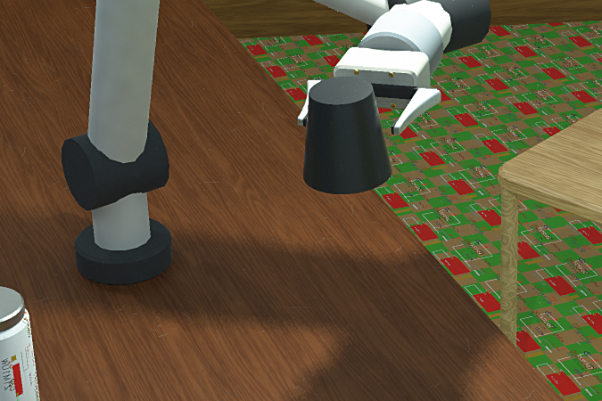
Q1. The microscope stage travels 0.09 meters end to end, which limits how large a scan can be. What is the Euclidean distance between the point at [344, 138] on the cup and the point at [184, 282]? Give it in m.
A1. 0.56 meters

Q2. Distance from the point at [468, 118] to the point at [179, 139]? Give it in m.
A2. 1.86 meters

